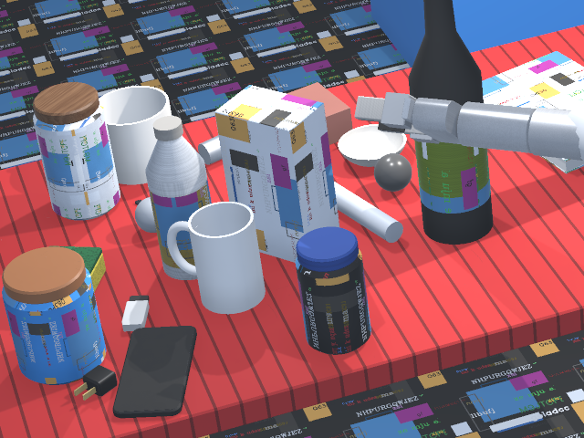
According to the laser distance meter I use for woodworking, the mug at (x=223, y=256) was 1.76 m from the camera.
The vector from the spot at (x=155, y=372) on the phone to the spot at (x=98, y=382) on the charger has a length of 0.05 m.
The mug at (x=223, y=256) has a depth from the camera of 1.76 m.
